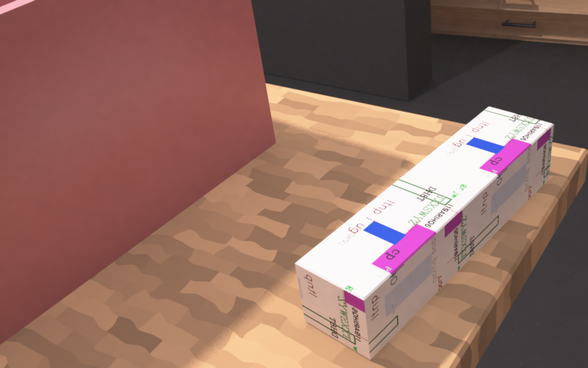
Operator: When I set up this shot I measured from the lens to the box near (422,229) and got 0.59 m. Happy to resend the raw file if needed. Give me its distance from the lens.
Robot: 0.59 m
